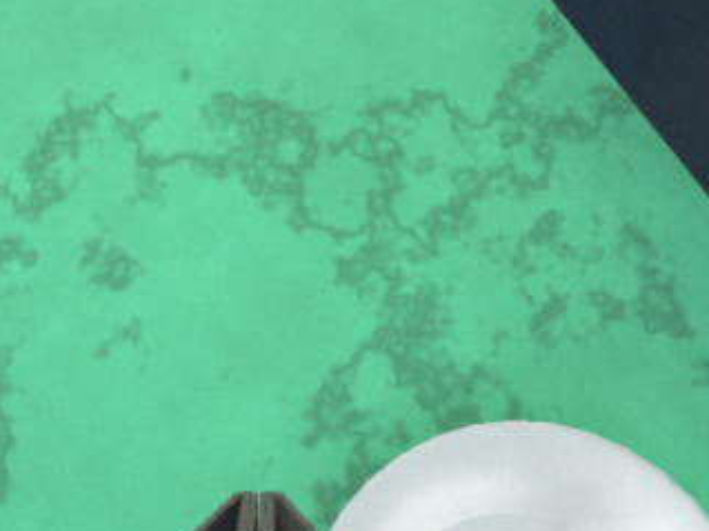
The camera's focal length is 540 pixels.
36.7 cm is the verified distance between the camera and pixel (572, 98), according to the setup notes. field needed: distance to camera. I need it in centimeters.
36.7 centimeters from the camera.
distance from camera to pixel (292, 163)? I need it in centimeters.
The camera is 33 centimeters from pixel (292, 163).
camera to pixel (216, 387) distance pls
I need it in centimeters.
29.1 centimeters from the camera.
